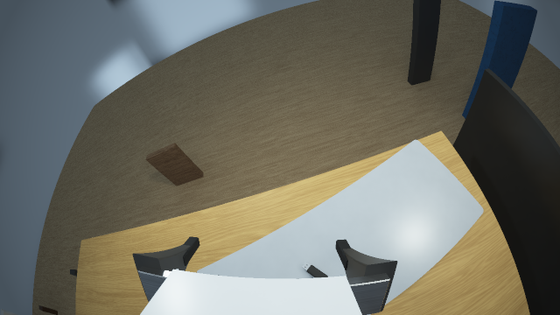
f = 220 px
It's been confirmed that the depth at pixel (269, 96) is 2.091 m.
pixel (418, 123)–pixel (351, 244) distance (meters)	1.492
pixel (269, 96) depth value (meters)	2.091
